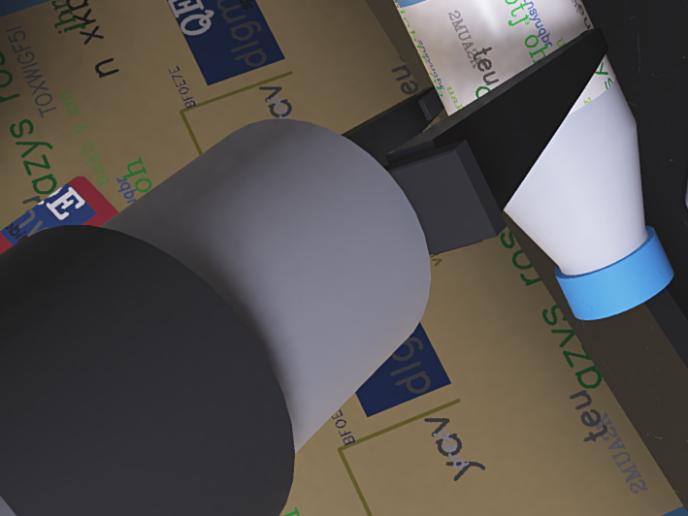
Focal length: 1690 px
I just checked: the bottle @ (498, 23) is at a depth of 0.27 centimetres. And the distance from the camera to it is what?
0.27 centimetres can't be right. It looks like about 42.9 centimetres.
